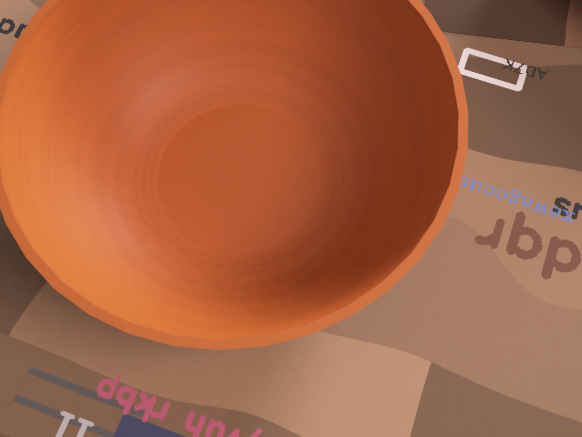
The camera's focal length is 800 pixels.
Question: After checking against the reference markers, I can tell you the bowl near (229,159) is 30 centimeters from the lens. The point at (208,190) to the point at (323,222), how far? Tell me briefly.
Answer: Going straight from the point at (208,190) to the point at (323,222) covers 4.5 centimeters.

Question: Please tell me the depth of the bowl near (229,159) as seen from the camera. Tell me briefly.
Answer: Seen from the camera, the bowl near (229,159) lies at a depth of 30 centimeters.

